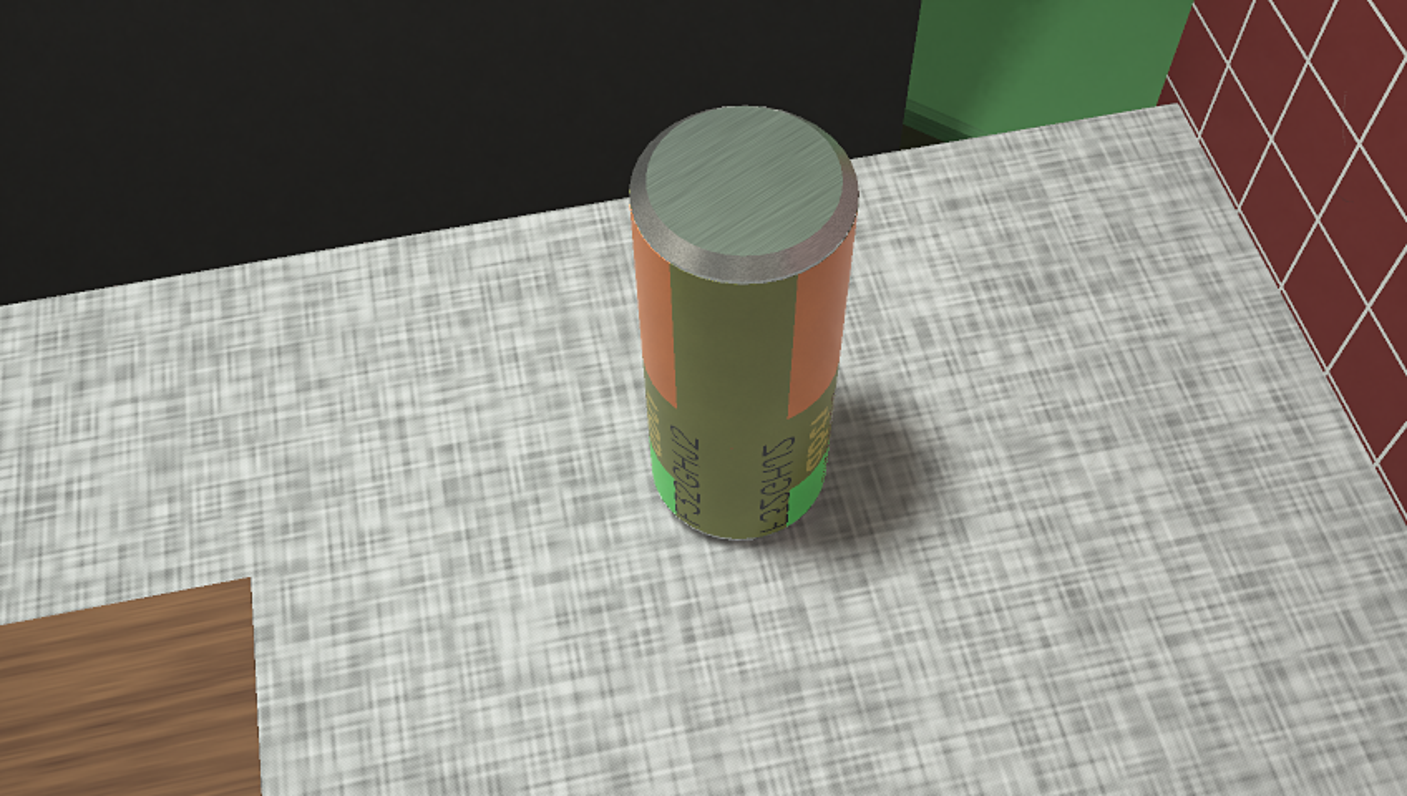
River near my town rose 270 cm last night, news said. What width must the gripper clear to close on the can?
5 cm.
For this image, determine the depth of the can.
33 cm.
